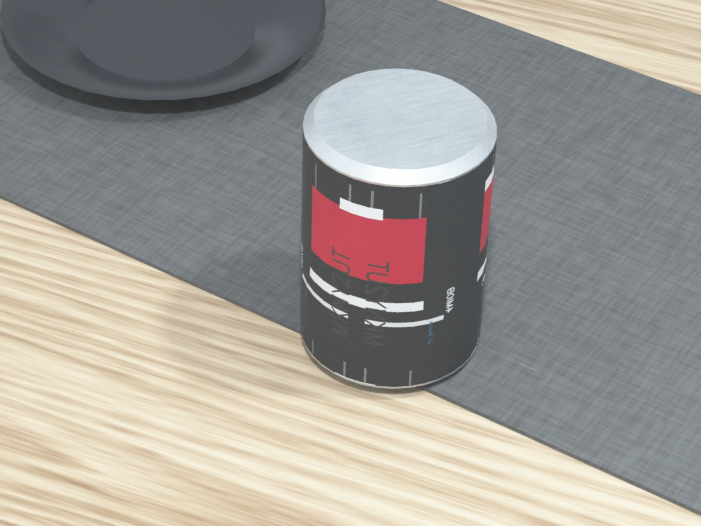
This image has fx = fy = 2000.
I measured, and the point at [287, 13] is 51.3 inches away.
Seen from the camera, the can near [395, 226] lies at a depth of 38.4 inches.
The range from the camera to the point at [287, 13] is 51.3 inches.
